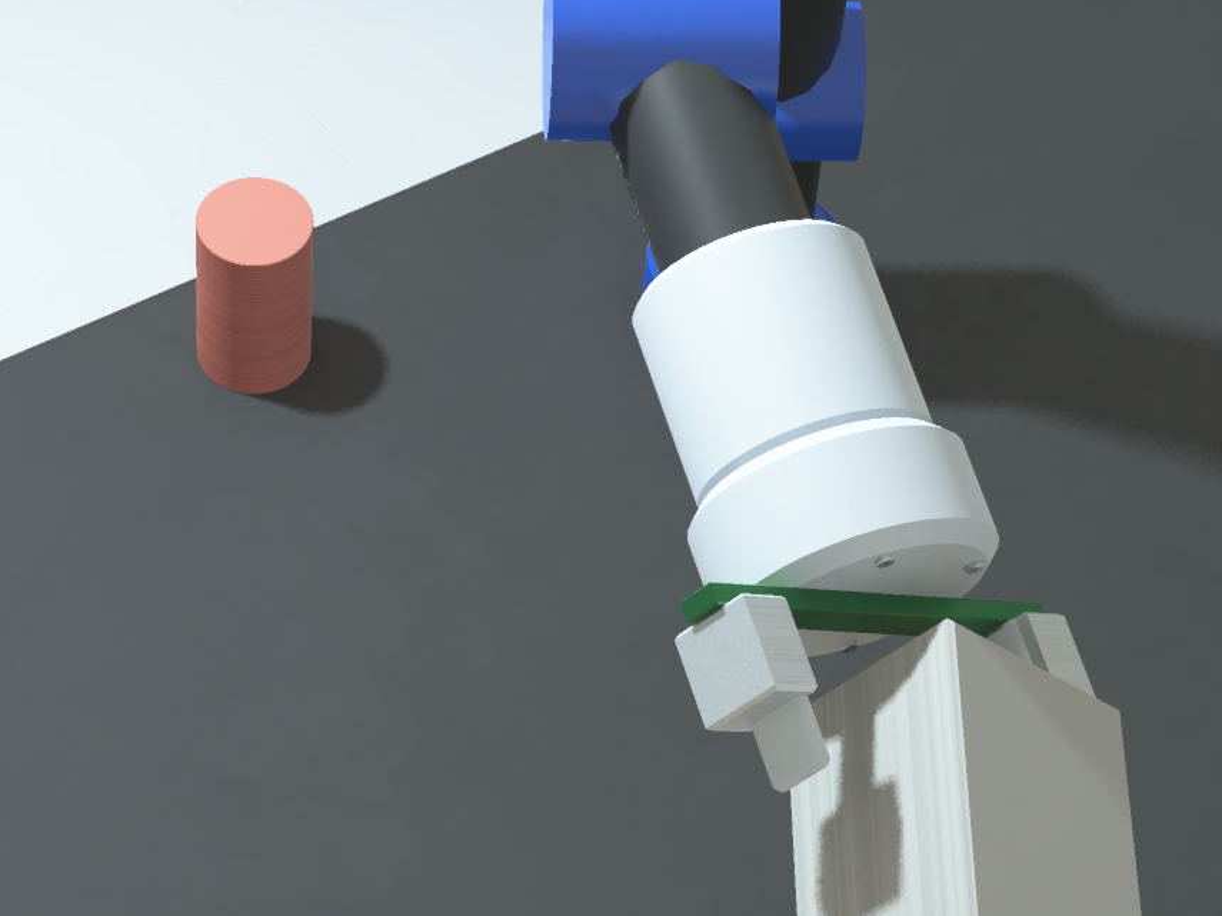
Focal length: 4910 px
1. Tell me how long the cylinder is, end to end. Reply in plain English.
0.08 m, roughly.
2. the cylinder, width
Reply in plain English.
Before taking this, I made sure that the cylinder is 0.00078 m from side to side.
0.00078 m can't be right. It looks like about 0.04 m.
